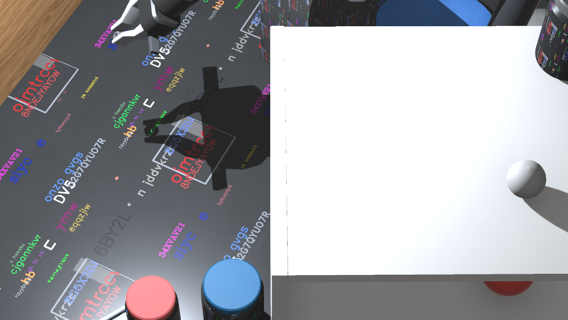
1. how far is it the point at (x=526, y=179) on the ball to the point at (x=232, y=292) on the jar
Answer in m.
about 0.51 metres
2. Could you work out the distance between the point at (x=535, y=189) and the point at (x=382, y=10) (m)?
about 0.81 metres
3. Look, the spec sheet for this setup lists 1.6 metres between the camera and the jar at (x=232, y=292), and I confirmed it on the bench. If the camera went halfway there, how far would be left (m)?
0.8 metres
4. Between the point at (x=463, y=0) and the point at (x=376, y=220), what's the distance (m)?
about 0.85 metres
